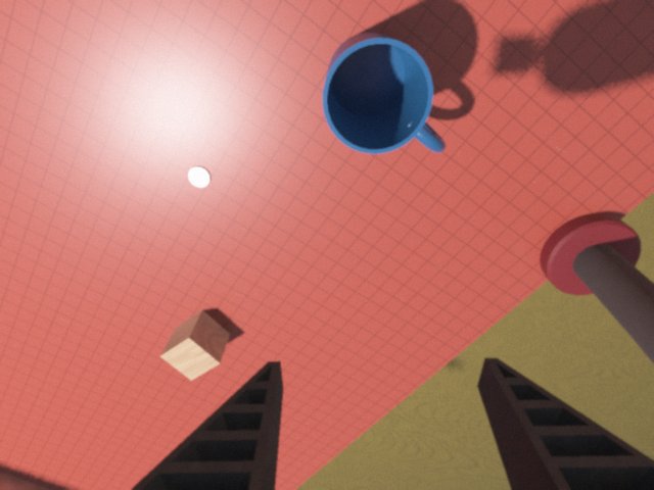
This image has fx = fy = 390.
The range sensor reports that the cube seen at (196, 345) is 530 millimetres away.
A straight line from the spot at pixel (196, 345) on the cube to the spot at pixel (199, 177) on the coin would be 226 millimetres long.
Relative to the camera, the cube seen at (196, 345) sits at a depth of 530 millimetres.
